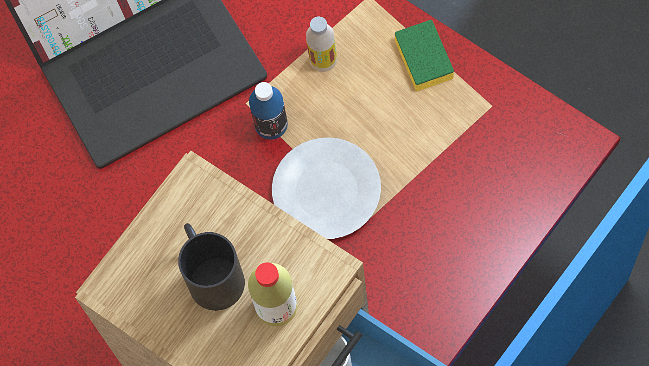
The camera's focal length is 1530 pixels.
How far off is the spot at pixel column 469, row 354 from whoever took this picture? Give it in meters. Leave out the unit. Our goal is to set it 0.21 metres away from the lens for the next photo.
3.27
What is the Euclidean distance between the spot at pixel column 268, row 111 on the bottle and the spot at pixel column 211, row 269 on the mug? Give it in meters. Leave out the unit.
0.57
